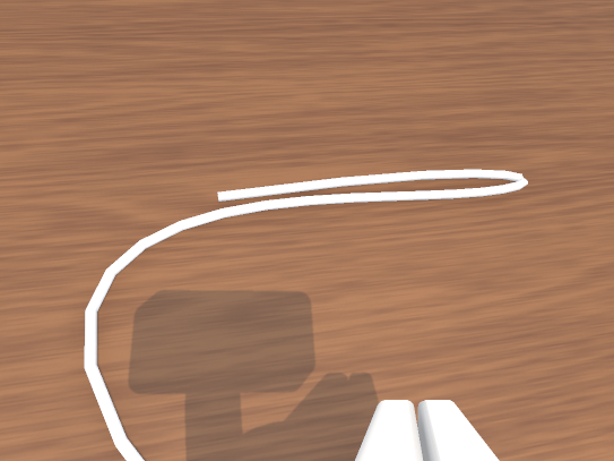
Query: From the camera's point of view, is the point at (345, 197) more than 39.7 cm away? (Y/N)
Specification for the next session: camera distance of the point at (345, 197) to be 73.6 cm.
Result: N
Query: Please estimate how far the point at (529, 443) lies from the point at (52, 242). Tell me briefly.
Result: Around 15.6 cm.
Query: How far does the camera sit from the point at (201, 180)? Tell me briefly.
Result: I'd estimate 20.3 cm.
